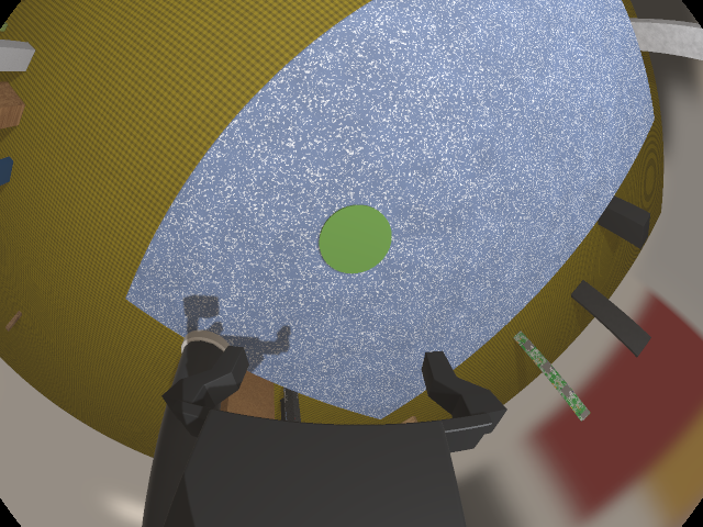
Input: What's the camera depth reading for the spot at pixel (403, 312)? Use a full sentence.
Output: Along the camera's viewing axis, the spot at pixel (403, 312) is 44.5cm out.
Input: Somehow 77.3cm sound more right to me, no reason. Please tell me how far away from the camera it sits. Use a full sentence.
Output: The camera sees the spot at pixel (403, 312) at a depth of 44.5cm.
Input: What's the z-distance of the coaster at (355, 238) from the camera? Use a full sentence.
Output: The camera is separated from the coaster at (355, 238) by 35.3cm.
